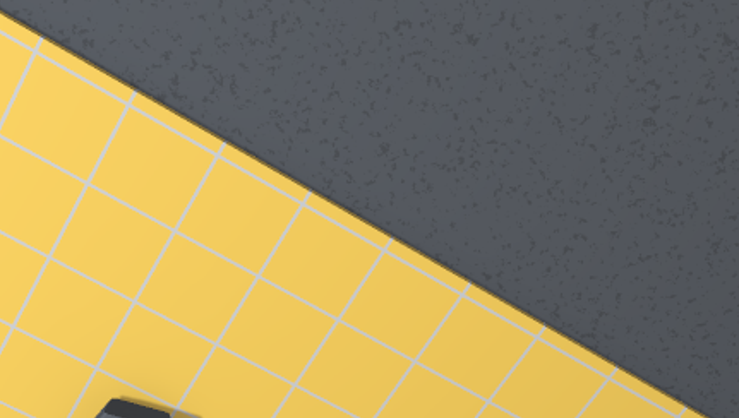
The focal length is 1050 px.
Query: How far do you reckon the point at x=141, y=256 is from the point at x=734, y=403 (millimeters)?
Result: 120 mm.
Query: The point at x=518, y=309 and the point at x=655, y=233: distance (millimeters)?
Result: 30 mm.
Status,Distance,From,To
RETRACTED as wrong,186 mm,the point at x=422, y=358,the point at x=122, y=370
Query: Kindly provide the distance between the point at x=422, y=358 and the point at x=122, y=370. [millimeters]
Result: 59 mm.
